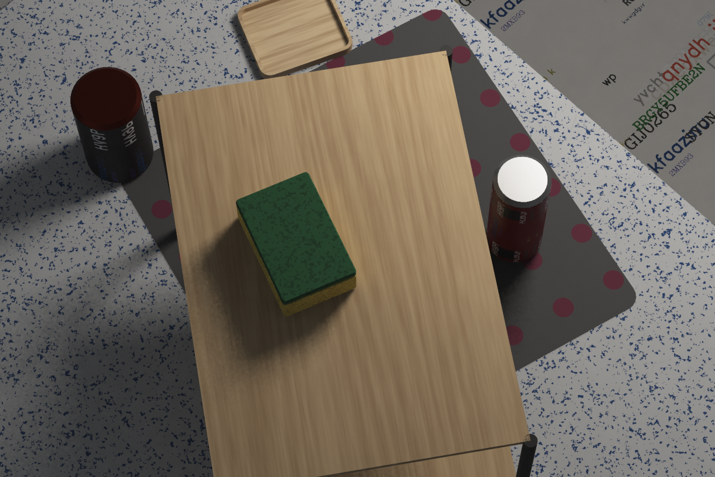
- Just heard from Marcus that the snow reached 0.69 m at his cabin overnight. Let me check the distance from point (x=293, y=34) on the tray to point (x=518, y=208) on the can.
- approx. 0.35 m
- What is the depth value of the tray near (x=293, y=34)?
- approx. 2.1 m
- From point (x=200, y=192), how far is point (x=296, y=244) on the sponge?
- approx. 0.11 m
